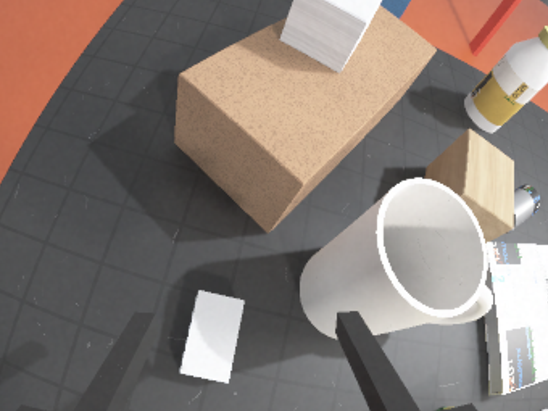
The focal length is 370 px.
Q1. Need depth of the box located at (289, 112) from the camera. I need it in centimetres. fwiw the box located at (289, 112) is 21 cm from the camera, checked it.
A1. 21 cm.

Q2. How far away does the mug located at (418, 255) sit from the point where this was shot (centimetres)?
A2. The depth is 22.3 cm.

